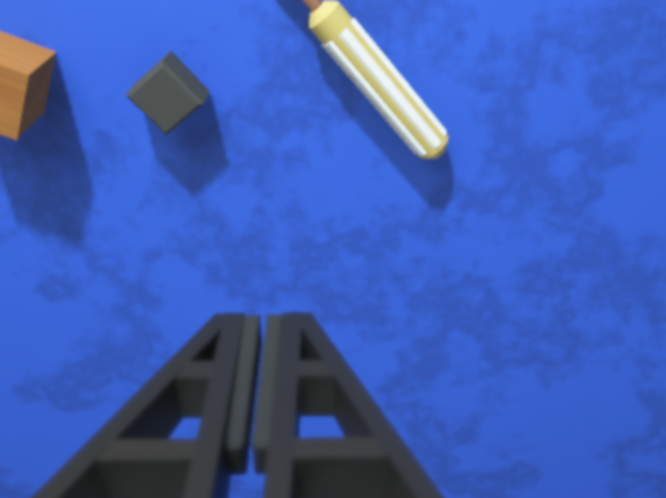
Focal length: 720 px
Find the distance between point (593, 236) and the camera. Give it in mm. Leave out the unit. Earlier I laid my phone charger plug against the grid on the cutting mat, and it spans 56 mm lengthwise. 280
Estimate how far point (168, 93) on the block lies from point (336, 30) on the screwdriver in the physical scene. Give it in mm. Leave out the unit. 59
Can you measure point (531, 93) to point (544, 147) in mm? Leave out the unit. 22
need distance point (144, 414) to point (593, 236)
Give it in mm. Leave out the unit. 234
